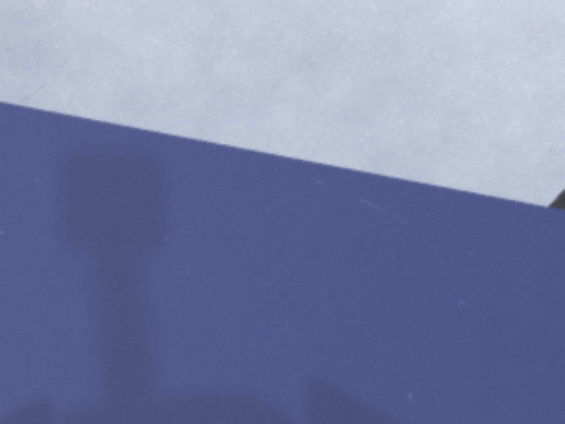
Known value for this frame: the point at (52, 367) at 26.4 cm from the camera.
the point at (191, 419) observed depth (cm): 27.2
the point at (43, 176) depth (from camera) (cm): 32.1
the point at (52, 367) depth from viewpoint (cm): 26.4
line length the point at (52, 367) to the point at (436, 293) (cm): 17.7
